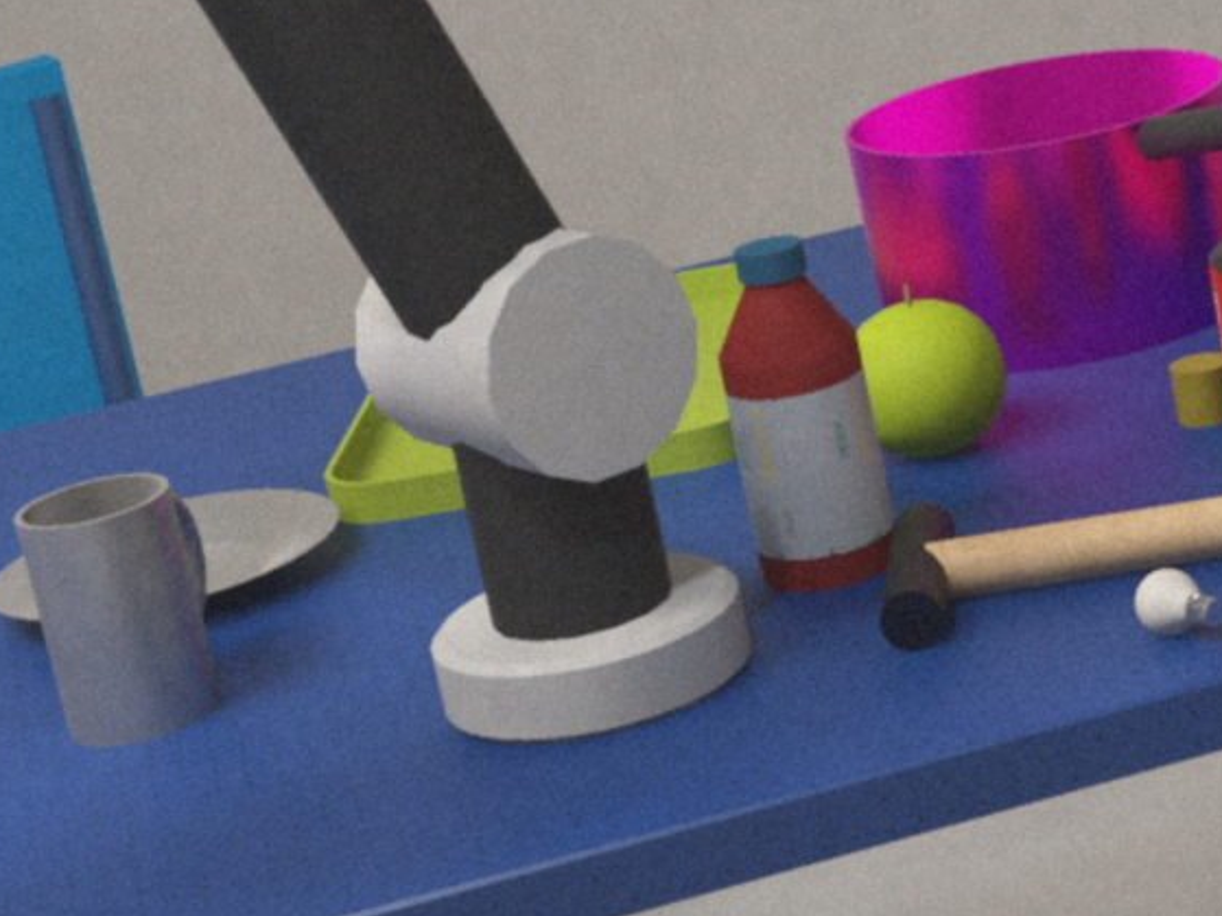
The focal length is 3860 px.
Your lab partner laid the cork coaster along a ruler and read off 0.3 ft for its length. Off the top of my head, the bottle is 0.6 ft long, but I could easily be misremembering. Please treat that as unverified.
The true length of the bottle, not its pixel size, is 0.5 ft.
